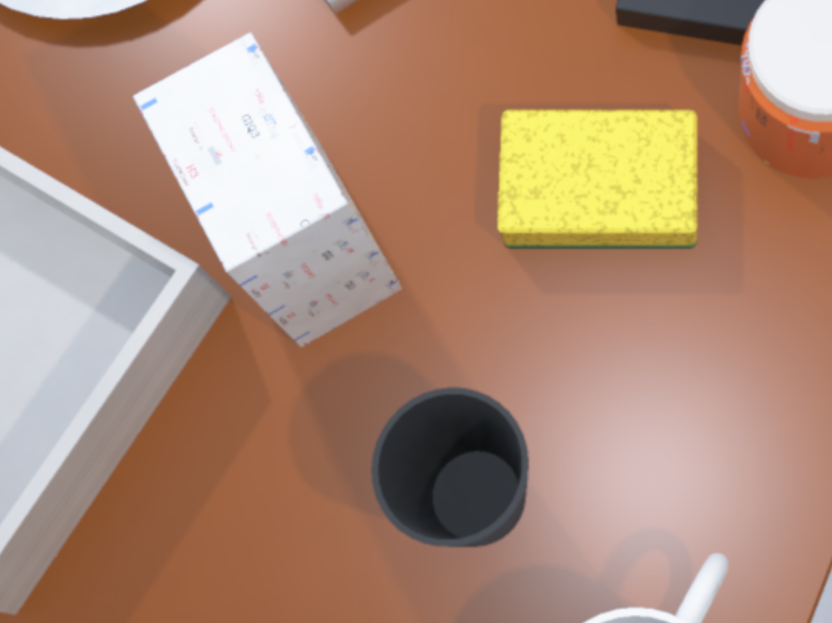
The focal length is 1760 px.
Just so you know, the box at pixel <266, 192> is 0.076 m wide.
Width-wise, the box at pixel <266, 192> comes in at 0.076 m.
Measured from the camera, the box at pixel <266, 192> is 0.974 m away.
